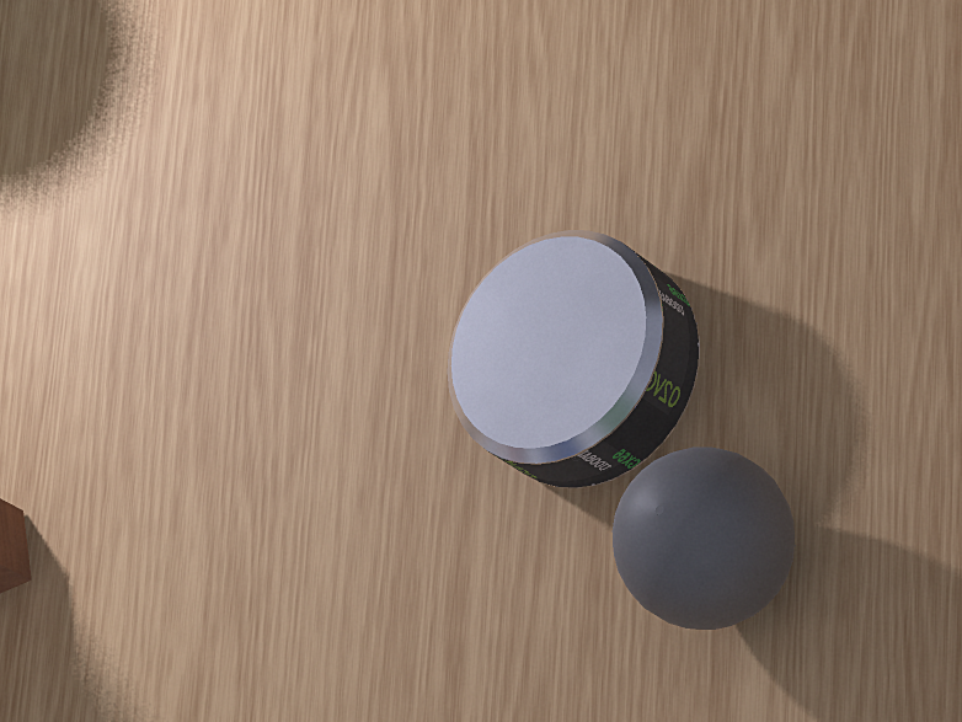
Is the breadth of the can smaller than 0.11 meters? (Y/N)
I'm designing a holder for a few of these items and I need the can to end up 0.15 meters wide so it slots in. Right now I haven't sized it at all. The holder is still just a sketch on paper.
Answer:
Y.
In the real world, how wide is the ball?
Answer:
0.06 meters.
